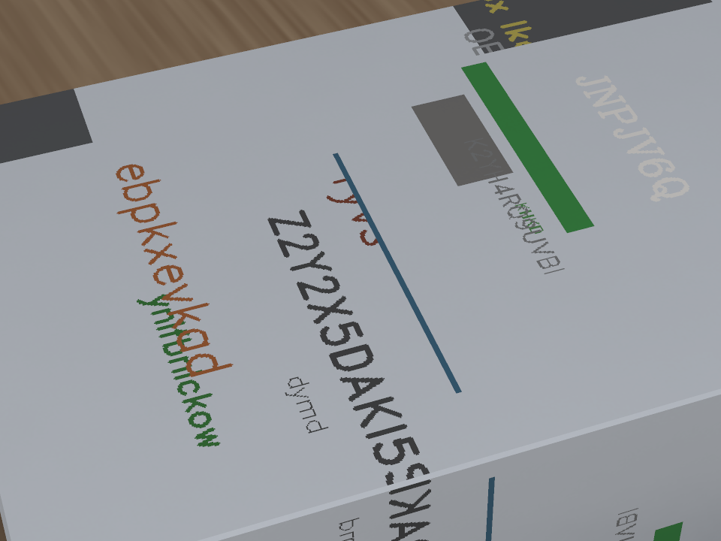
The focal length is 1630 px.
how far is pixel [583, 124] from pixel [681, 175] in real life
Around 0.029 meters.
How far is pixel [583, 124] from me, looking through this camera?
Around 0.4 meters.
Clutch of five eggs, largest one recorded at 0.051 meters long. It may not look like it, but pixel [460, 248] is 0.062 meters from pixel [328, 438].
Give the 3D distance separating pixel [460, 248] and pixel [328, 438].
0.062 meters.
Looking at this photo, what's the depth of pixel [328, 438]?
Around 0.328 meters.
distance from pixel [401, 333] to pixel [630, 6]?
Around 0.134 meters.
